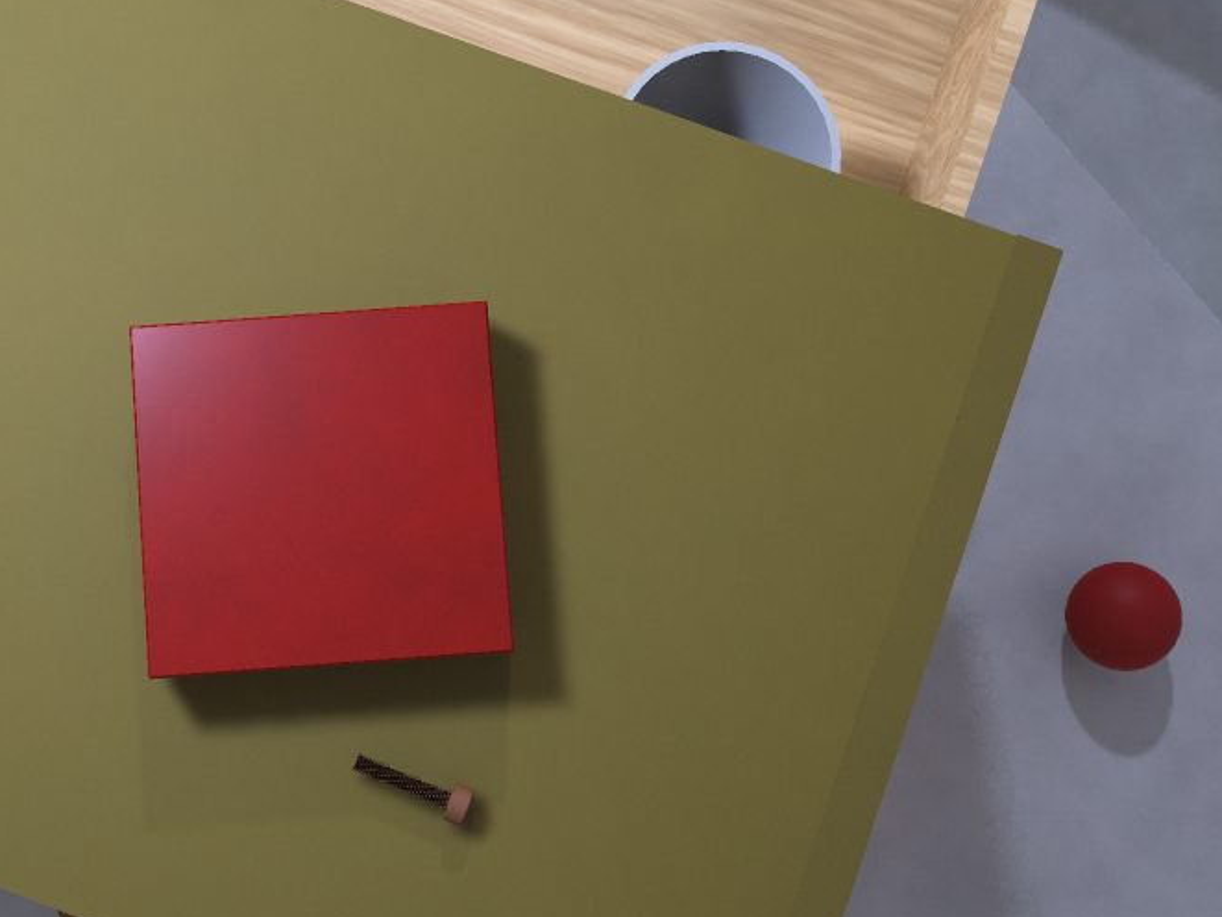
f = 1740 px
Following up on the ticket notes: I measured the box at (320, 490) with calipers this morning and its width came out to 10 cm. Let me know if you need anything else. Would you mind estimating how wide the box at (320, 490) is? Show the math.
Actual size ≈ 10.0 cm (given)
There's nothing to calculate: the width is 10.0 cm.
